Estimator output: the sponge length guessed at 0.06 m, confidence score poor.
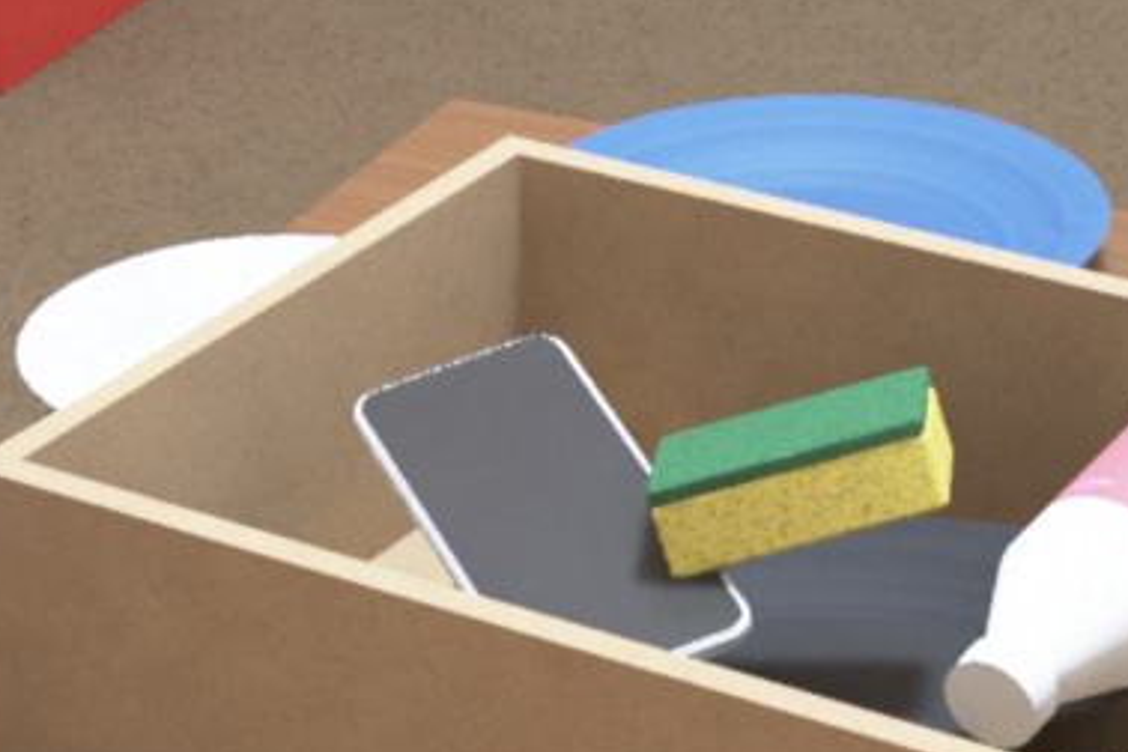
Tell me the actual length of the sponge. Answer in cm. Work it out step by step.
Depth ≈ 152.6 cm
Edge pixels: (654, 513), (945, 434)
Size in pixels = √((945 − 654)² + (513 − 434)²) = 302 px
Focal length ≈ 5020 px
Physical size = depth × size in pixels / focal length = 152.6 × 302 / 5020 = 9.2 cm
